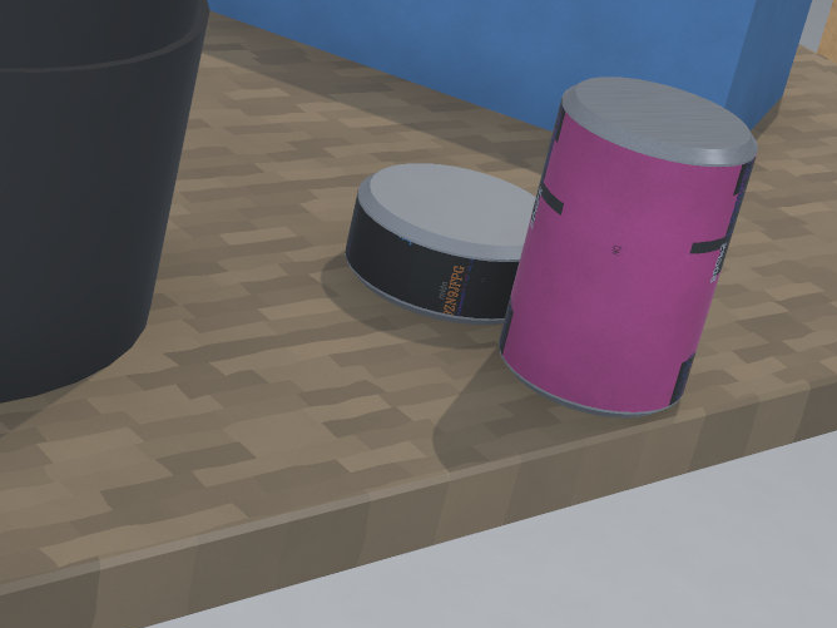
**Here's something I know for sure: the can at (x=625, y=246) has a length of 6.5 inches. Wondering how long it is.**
6.5 inches

